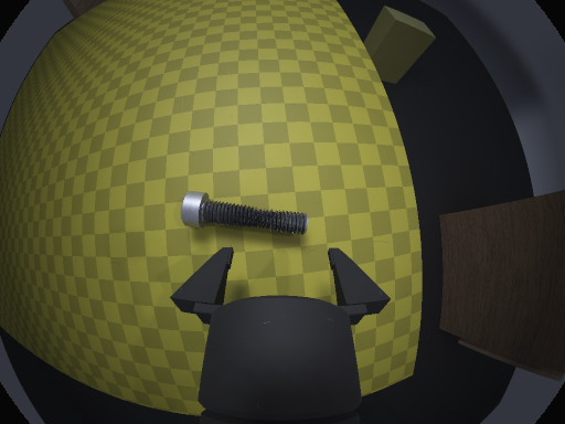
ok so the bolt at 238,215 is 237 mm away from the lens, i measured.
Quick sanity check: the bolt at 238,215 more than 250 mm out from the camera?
No
